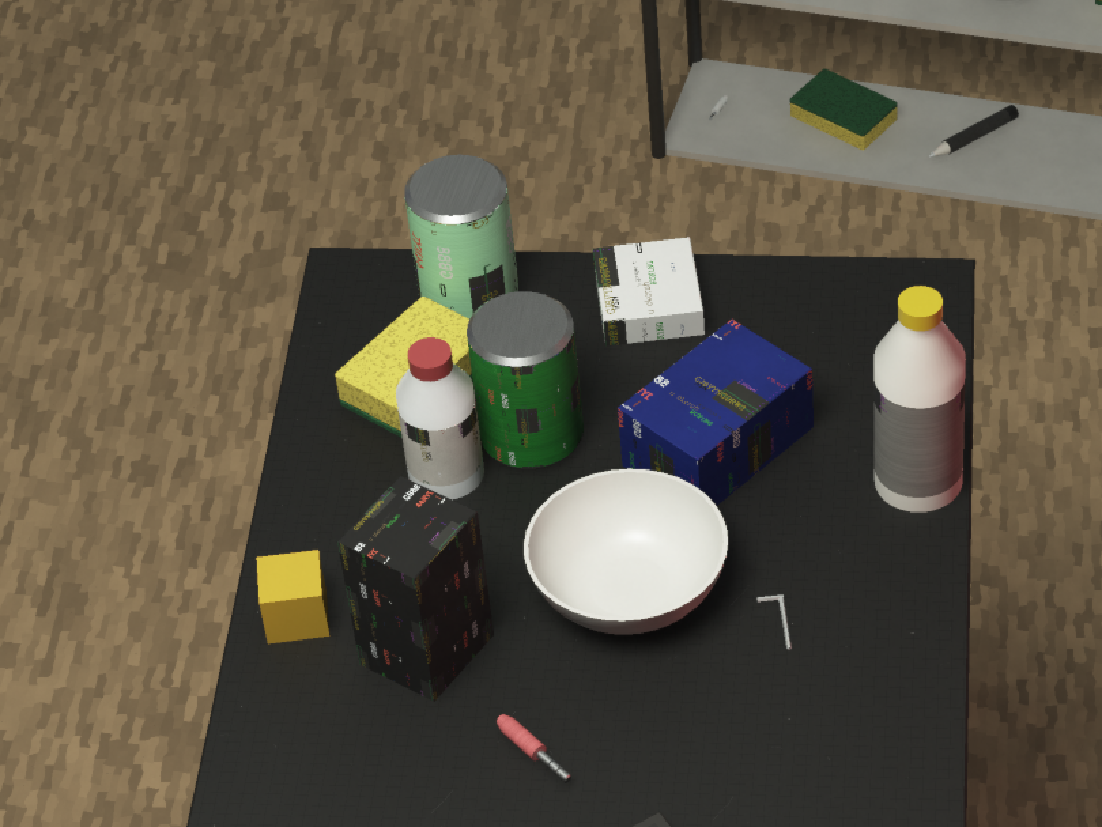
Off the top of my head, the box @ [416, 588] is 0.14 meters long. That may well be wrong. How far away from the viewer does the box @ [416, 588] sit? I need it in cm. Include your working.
Real size ~ 15.2 cm
Endpoints: (400, 476), (432, 700)
Size in the image = sqrt((432 - 400)**2 + (700 - 476)**2) = 226 px
Focal length ~ 3320 px
Distance = focal length * real size / size in the image = 3320 * 15.2 / 226 = 223.3 cm
